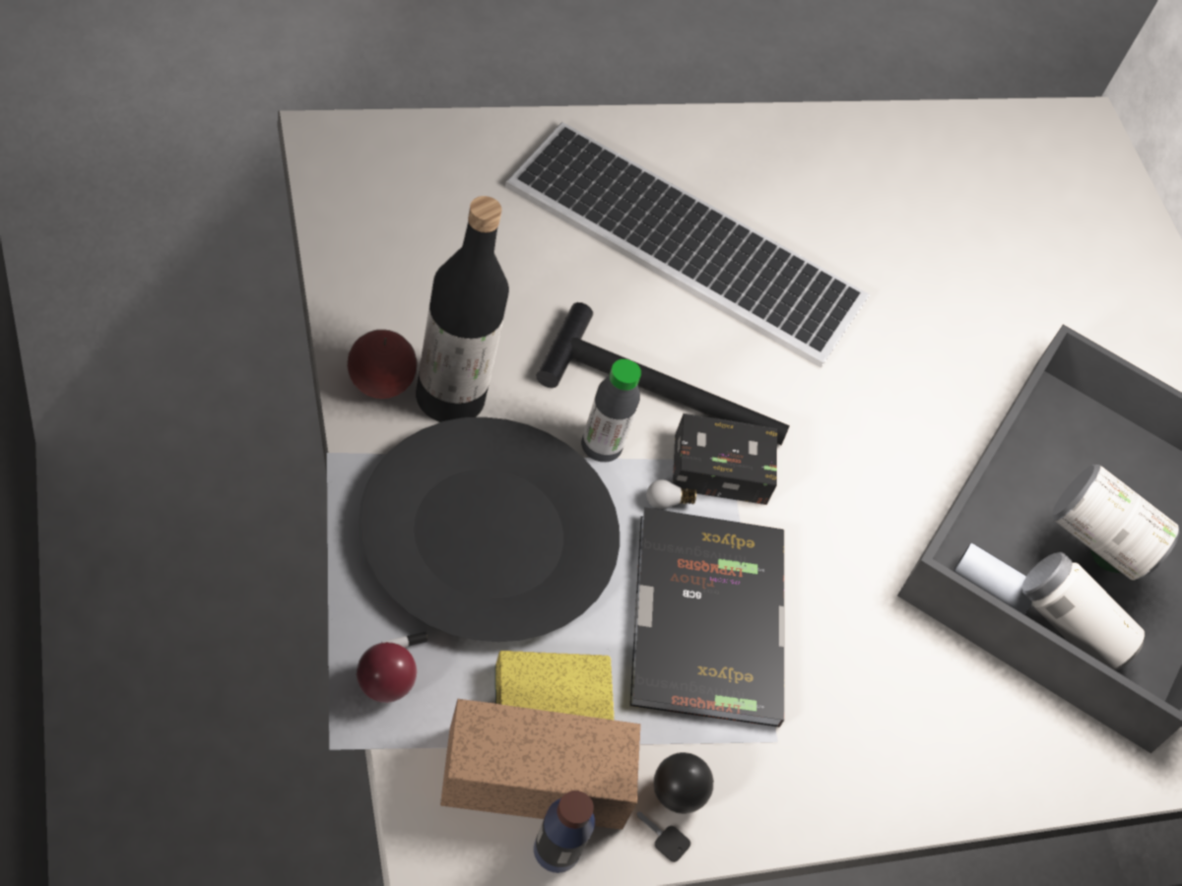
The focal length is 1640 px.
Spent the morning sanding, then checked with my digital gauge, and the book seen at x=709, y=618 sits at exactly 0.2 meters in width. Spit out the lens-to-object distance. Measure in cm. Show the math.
Real size = 20.0 cm (given)
Opposite edges: (636, 612), (783, 621)
Size in pixels = sqrt((783 - 636)^2 + (621 - 612)^2) = 147 px
Distance from the camera = focal length * real size / size in pixels = 1640 * 20.0 / 147 = 223.1 cm
